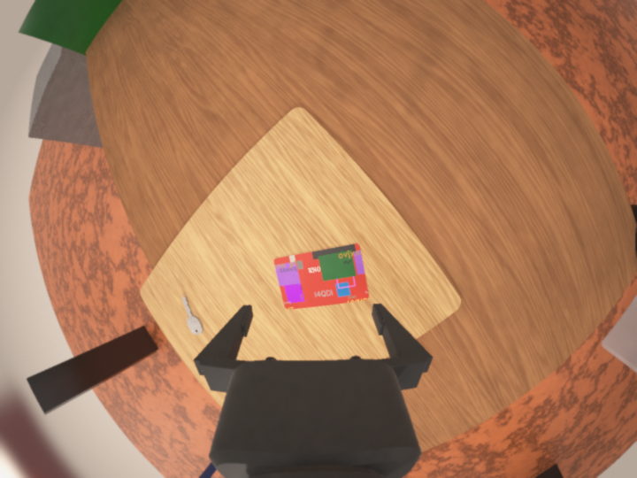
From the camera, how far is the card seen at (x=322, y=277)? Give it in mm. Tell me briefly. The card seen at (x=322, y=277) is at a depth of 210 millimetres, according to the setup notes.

Based on your figure, 210 millimetres.

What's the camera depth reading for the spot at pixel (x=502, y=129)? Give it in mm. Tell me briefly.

161 millimetres.

